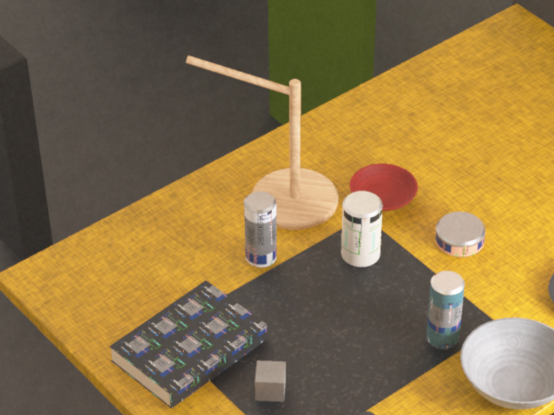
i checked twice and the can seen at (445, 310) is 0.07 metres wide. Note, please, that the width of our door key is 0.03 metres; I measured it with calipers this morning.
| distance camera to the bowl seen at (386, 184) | 4.06 metres |
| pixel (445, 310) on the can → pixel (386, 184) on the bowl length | 0.56 metres |
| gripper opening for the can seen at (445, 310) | 0.07 metres |
